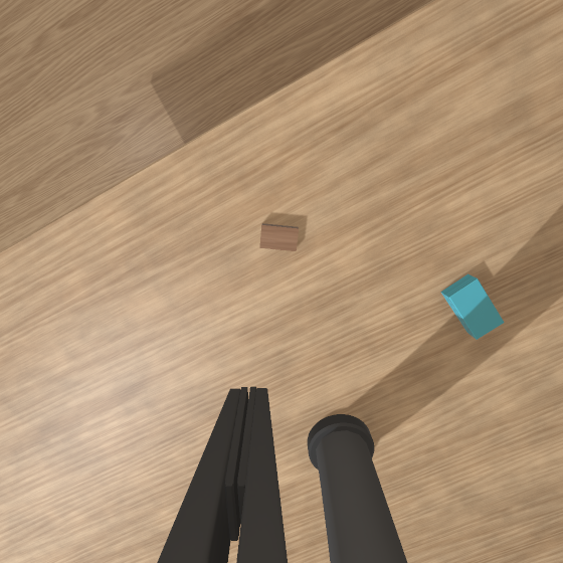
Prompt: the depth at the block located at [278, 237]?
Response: 36.2cm

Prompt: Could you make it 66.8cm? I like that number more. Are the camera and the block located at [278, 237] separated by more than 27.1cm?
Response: Yes

